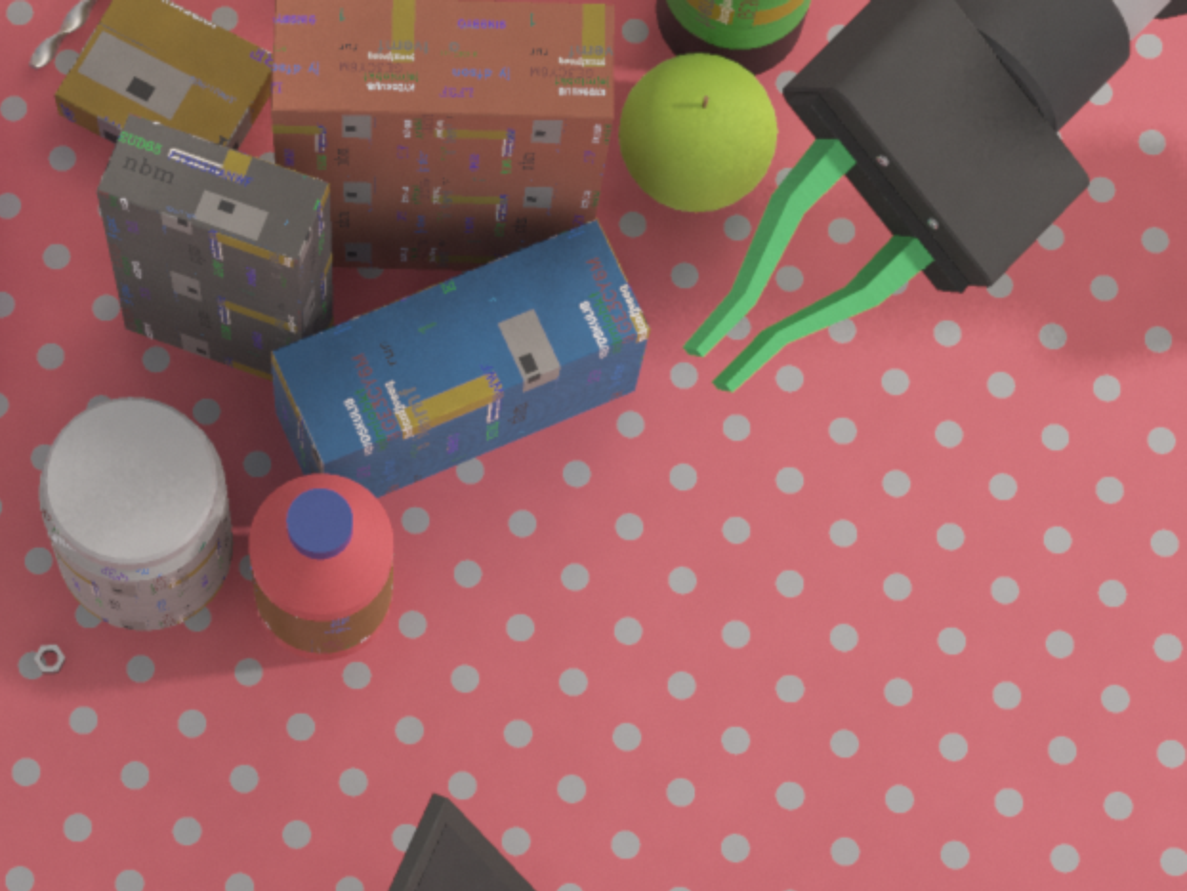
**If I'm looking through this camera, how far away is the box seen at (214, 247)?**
about 5.2 ft

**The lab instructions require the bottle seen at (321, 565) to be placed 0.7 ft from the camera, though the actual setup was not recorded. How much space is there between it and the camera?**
about 5.3 ft

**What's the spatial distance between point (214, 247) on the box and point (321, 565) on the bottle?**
about 0.5 ft

